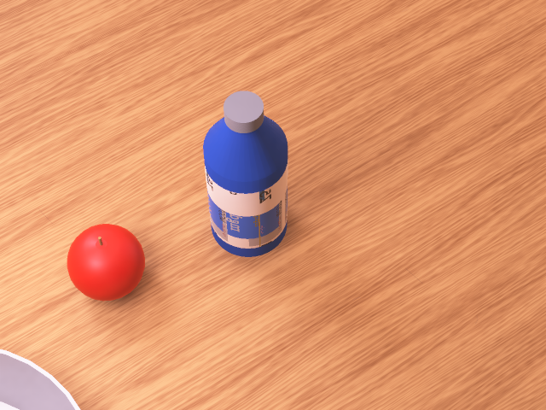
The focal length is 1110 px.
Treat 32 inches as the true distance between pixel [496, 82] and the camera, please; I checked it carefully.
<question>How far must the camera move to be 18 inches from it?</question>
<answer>14 inches</answer>
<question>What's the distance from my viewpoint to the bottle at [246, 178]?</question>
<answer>25.9 inches</answer>
